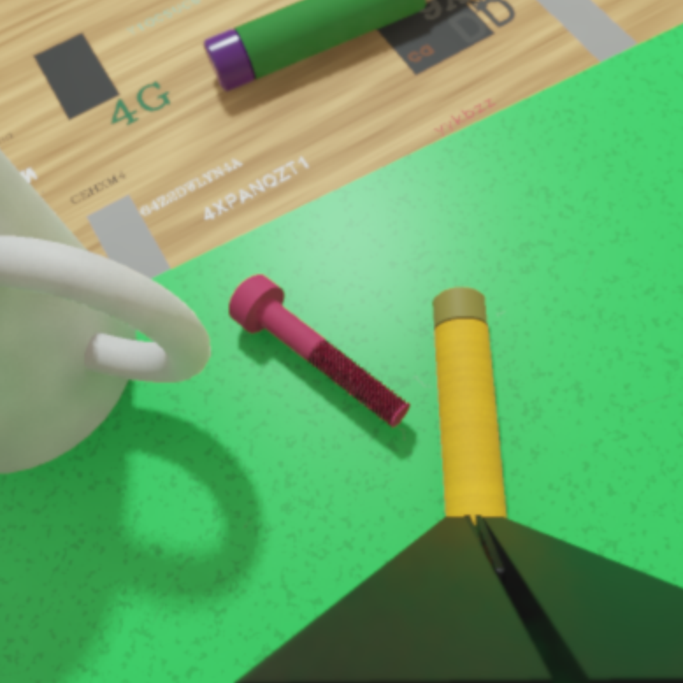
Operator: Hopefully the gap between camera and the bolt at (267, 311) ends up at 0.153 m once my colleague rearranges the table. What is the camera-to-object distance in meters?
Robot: about 0.189 m
